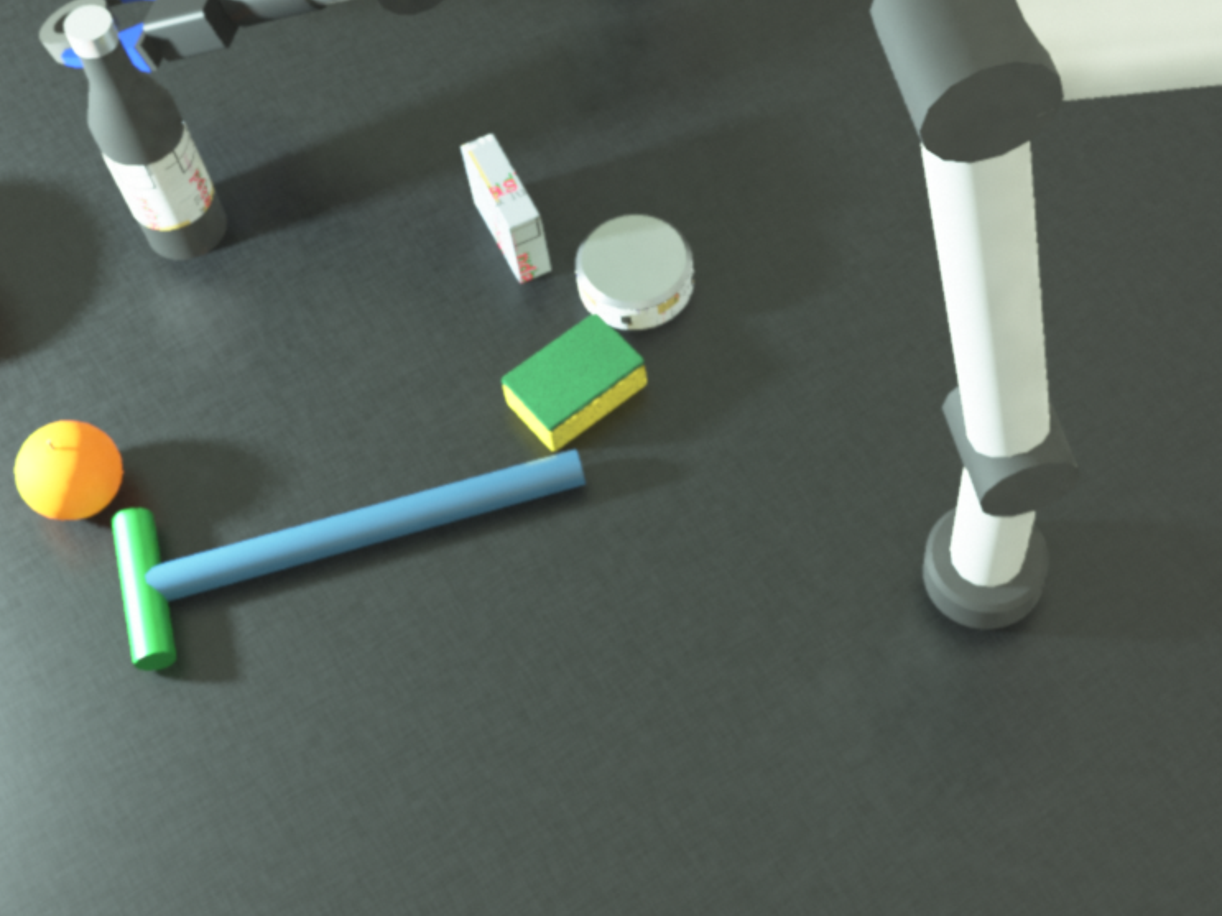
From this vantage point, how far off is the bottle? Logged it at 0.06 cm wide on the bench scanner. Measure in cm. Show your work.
0.06 cm can't be right, so I'll go by the picture.
Physical size ≈ 5.8 cm
Edges: (101, 151), (177, 112)
Apparent size = √((177 − 101)² + (151 − 112)²) = 85 px
Focal length ≈ 1860 px
Depth = focal length × physical size ÷ apparent size = 1860 × 5.8 ÷ 85 = 126.9 cm
